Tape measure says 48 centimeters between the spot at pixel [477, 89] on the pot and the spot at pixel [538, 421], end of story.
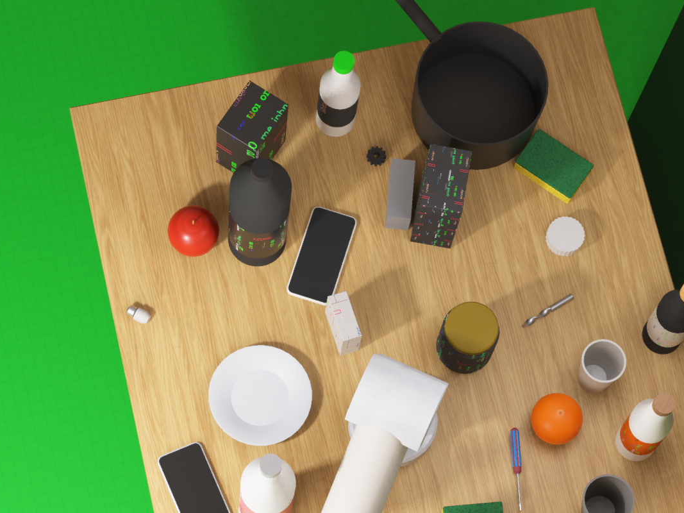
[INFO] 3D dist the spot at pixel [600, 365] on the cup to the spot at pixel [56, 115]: 109 centimeters
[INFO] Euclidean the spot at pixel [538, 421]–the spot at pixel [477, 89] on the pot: 48 centimeters
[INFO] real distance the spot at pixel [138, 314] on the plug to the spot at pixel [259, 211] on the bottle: 26 centimeters
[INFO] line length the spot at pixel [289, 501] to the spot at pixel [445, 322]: 32 centimeters
